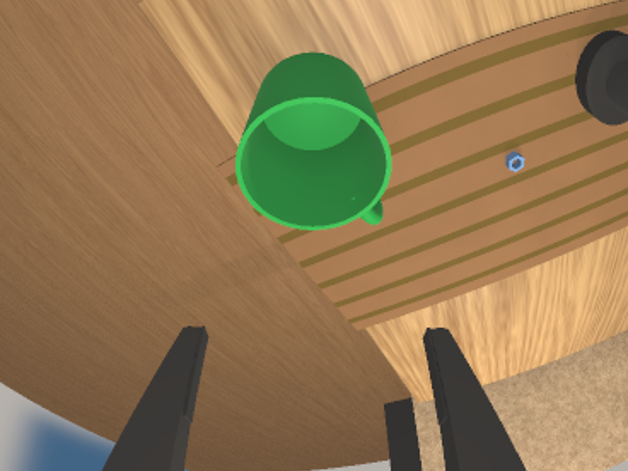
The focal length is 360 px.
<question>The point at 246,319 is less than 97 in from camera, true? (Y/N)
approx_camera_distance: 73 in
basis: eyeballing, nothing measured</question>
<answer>Y</answer>
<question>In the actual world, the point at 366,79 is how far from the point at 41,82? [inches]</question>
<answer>Roughly 45 in.</answer>
